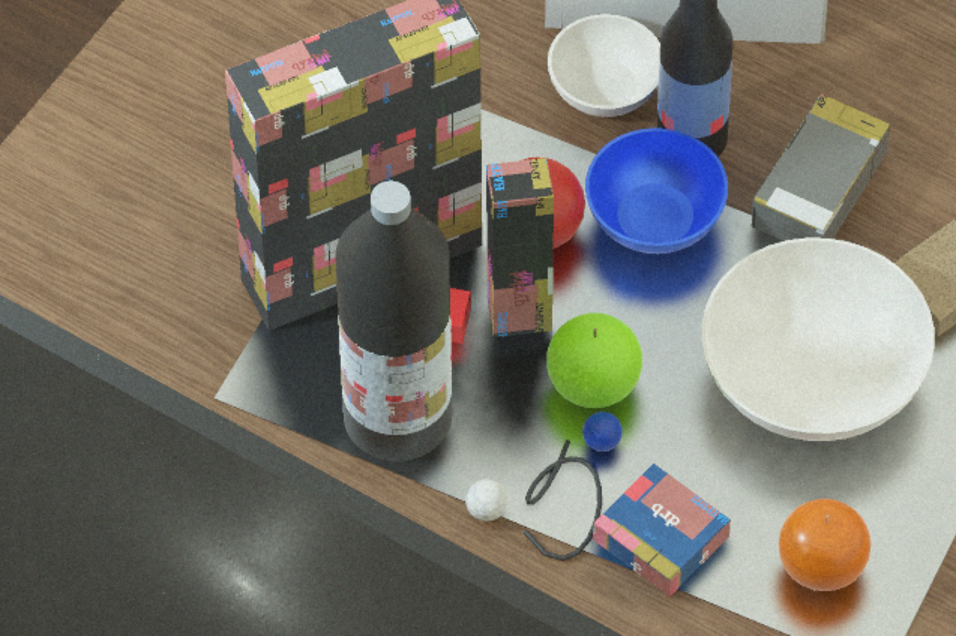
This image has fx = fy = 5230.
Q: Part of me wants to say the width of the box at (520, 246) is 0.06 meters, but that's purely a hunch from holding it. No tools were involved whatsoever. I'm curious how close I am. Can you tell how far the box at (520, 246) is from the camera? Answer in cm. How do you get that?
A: Physical size ≈ 5.4 cm
Edges: (487, 247), (553, 247)
Size in the image = 553 - 487 = 66 px
Depth = focal length · physical size / size in the image = 5230 · 5.4 / 66 = 427.9 cm
